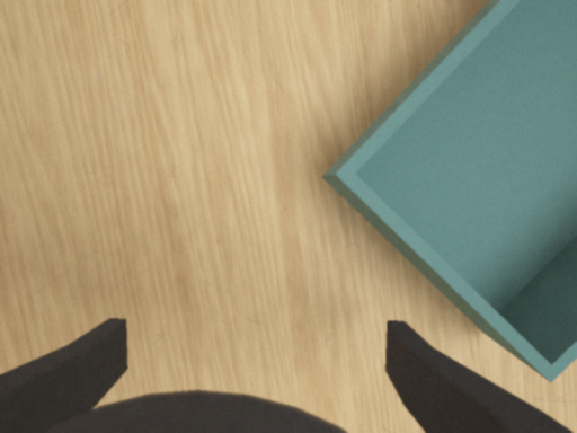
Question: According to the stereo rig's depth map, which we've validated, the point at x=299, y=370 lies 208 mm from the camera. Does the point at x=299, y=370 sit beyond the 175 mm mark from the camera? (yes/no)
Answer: Yes

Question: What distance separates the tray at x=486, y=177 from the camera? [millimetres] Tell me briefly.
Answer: Depth: 196 mm.

